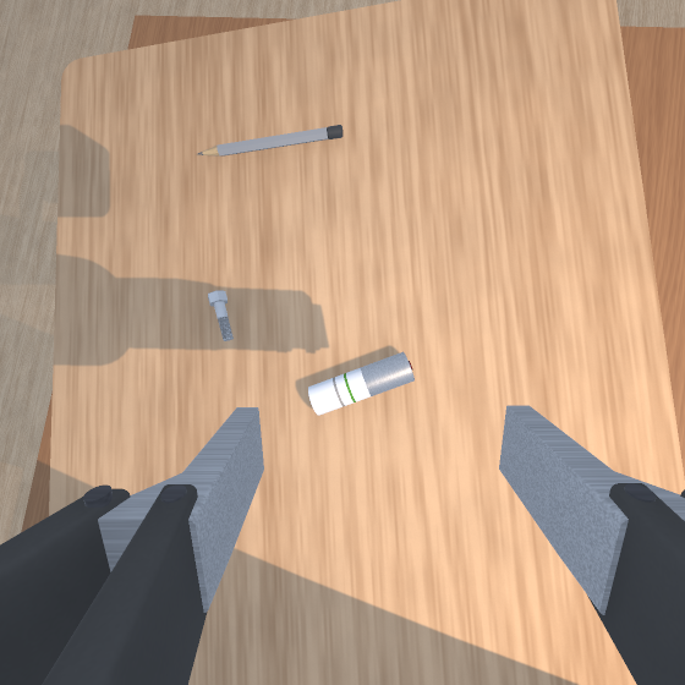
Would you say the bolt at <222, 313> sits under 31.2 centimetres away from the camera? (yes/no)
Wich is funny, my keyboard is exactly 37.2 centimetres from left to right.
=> Yes.
